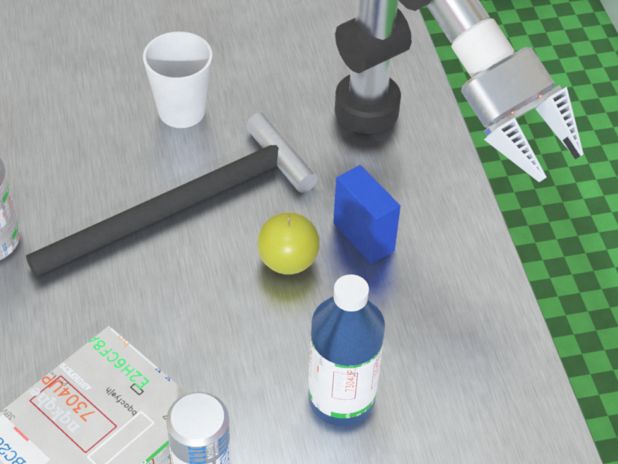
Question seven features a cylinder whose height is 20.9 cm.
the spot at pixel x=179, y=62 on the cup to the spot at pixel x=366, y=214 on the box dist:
31.7 cm.
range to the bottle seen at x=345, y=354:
111.4 cm.
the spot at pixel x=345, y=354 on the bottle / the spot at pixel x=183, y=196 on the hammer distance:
33 cm.
